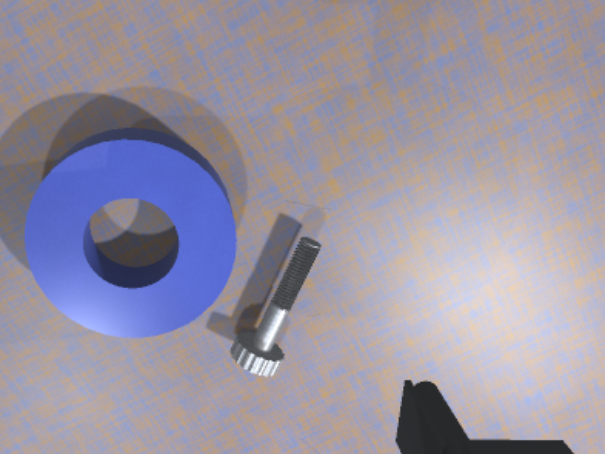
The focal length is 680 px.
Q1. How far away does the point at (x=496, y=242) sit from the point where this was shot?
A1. 26.3 cm

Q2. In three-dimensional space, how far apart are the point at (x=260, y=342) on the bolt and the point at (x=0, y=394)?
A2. 10.6 cm

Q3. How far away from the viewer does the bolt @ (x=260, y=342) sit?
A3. 24.6 cm

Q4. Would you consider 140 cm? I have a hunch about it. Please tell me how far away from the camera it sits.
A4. 24.6 cm

